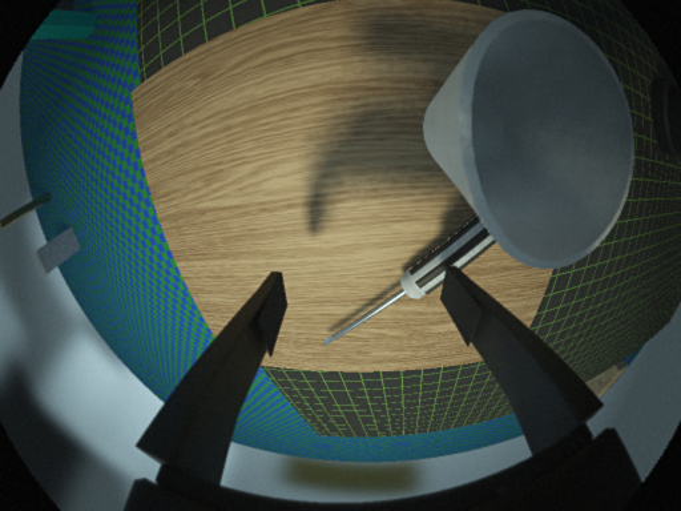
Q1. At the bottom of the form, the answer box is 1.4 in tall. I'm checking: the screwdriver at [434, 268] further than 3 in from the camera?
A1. yes

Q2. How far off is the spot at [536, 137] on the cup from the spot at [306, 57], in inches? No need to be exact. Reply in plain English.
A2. Roughly 5 in in a straight line.

